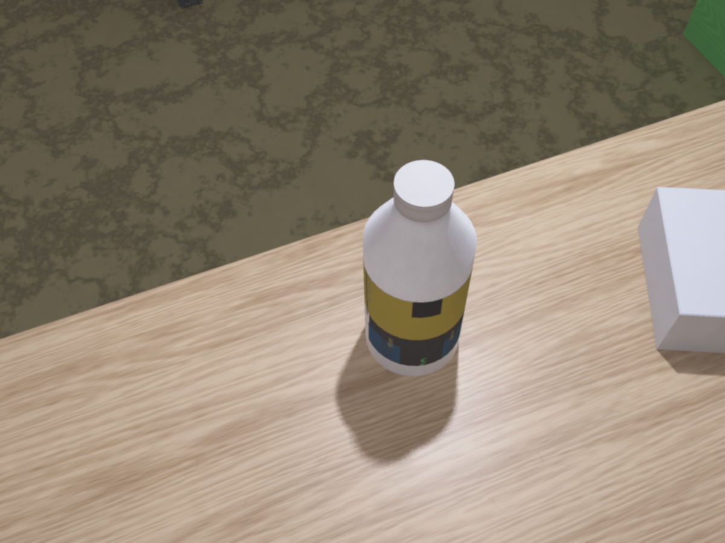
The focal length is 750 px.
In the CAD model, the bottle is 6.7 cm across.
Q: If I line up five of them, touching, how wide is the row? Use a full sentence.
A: That would be 33.5 cm.
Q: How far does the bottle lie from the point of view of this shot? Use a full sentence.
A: The distance between the lens and the bottle is 44 cm.
